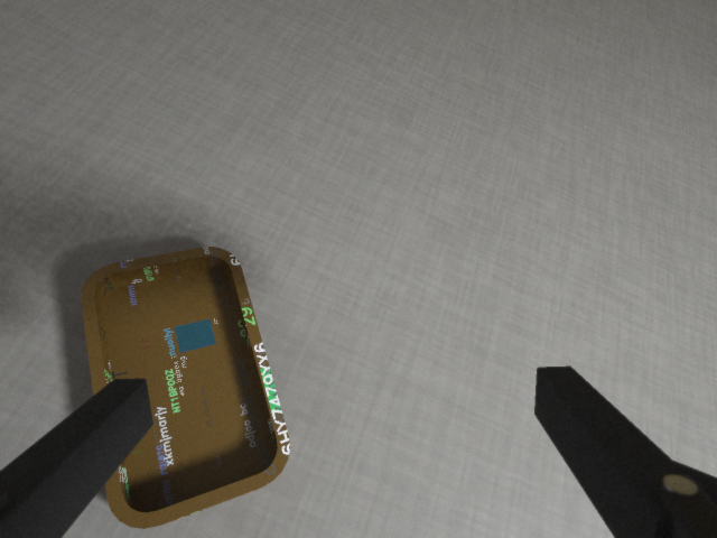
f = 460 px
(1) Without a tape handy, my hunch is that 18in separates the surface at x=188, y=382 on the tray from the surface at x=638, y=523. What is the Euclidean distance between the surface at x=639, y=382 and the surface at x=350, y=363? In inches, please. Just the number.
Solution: 6
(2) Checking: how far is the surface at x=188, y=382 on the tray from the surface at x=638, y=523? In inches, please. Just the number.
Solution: 7
